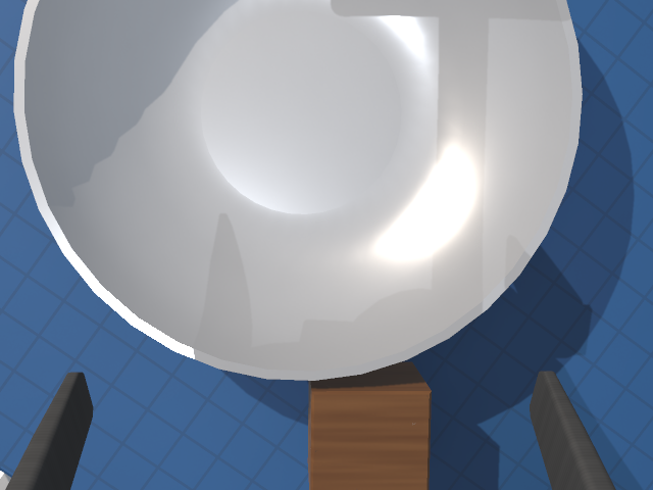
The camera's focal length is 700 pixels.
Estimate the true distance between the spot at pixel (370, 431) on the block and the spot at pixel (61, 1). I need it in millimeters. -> 160 mm
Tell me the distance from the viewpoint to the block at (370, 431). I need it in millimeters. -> 218 mm
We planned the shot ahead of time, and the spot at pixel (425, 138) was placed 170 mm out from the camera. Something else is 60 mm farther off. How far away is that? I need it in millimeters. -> 230 mm
